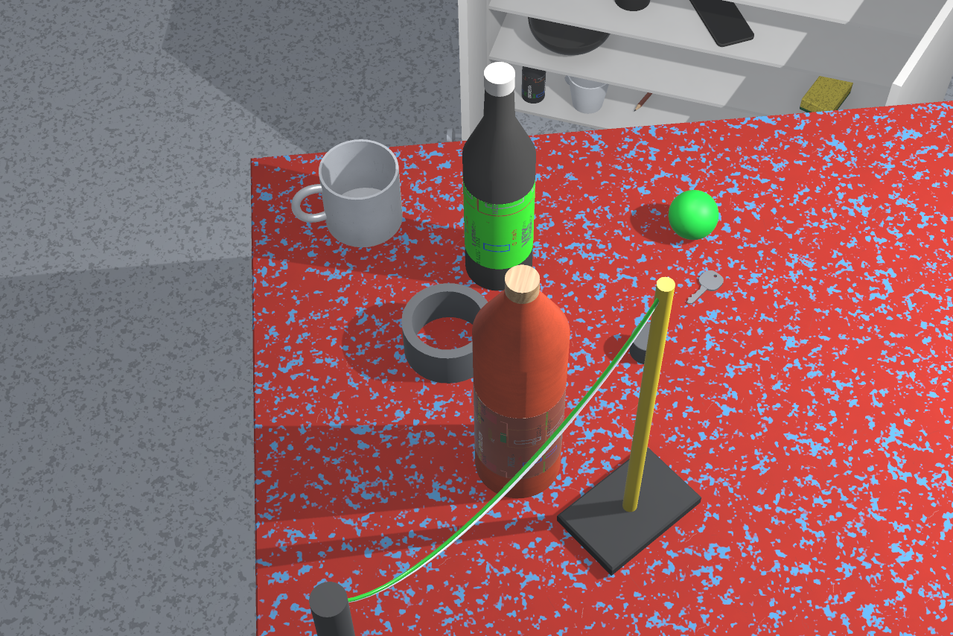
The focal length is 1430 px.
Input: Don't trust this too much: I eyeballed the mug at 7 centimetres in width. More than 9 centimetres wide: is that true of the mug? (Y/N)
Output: Y
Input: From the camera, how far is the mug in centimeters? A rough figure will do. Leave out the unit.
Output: 167
